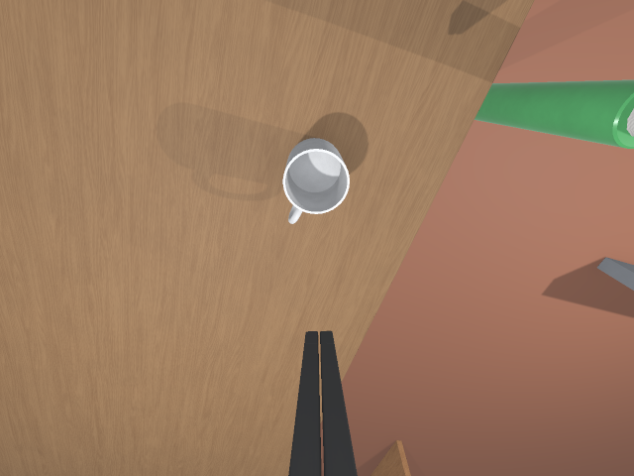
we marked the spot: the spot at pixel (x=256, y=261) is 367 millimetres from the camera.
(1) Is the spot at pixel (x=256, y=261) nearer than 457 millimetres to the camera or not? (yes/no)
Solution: Yes.
